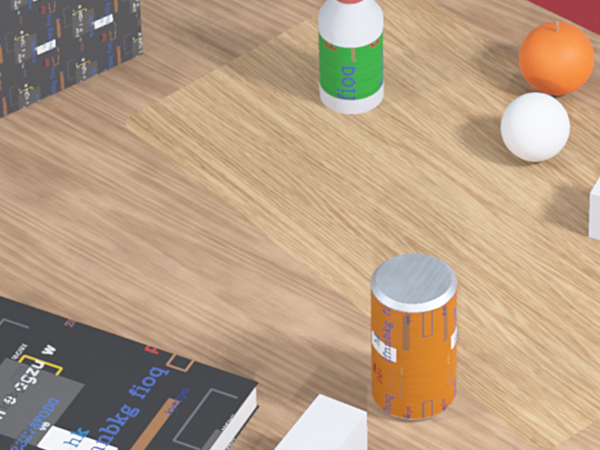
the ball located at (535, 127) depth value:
3.59 meters.
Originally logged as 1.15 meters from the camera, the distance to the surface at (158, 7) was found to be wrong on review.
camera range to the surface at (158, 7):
3.79 meters.
